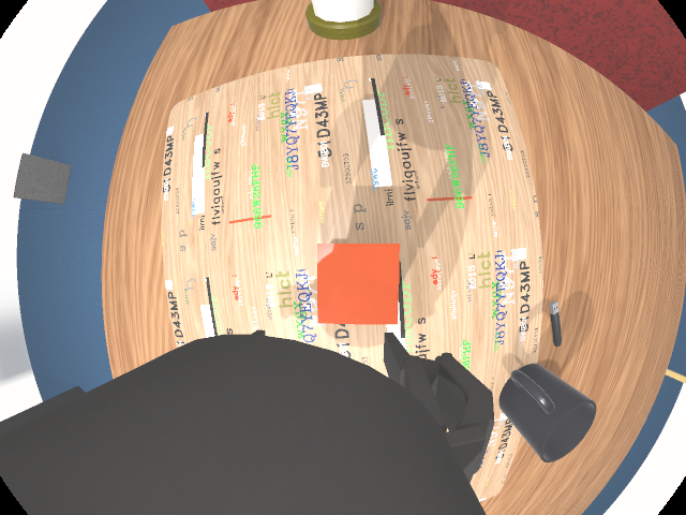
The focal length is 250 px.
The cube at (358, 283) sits 6.5 inches from the camera.
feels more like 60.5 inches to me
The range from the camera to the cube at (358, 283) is 6.5 inches.
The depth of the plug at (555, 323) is 7.7 inches.
